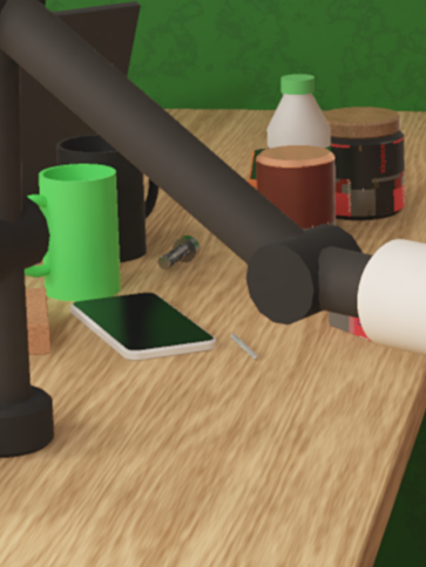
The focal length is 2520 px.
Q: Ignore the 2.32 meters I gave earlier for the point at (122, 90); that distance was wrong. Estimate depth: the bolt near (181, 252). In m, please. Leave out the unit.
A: 2.23
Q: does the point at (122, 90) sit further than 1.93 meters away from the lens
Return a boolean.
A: false
